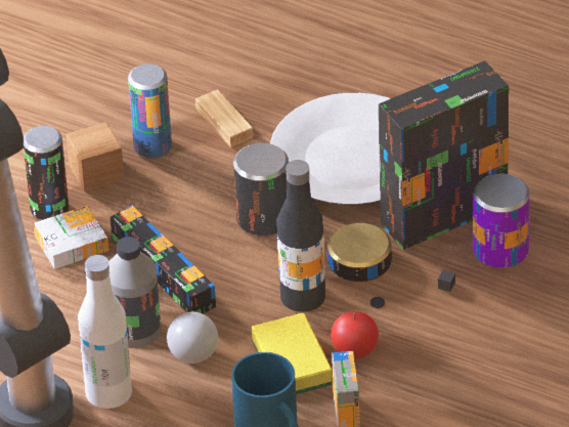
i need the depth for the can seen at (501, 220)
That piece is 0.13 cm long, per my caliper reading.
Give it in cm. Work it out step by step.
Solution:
0.13 cm can't be right, so I'll go by the picture.
Real span ~ 12.6 cm
Edge pixels: (501, 174), (501, 267)
Apparent span = 267 - 174 = 93 px
Focal length ~ 3830 px
Depth = focal length * real span / apparent span = 3830 * 12.6 / 93 = 518.9 cm
